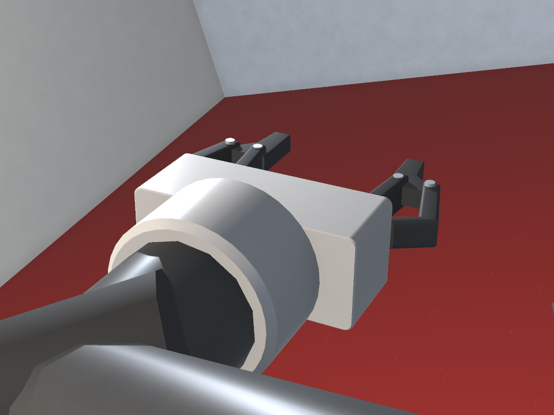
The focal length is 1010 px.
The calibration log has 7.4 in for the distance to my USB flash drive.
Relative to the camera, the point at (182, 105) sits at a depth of 149.6 in.
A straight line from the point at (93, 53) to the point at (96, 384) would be 127.5 in long.
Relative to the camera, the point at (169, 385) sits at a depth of 9.1 in.
